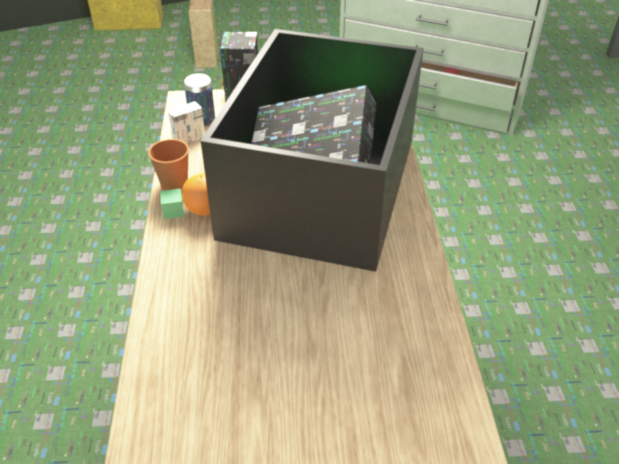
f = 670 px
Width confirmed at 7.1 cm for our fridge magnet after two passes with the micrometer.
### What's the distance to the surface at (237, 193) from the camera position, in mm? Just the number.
1126

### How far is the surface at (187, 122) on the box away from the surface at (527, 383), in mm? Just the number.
1188

